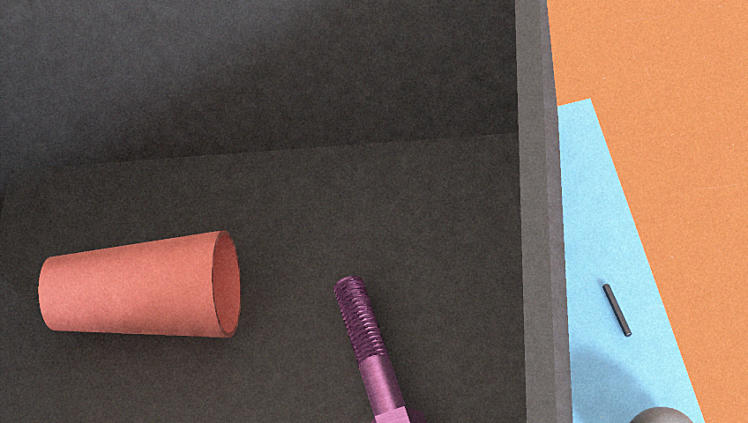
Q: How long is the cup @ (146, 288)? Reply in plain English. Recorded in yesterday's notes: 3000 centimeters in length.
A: 3000 centimeters can't be right. It looks like about 12.6 centimeters.
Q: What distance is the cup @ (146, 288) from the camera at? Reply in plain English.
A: I'd estimate 82.6 centimeters.
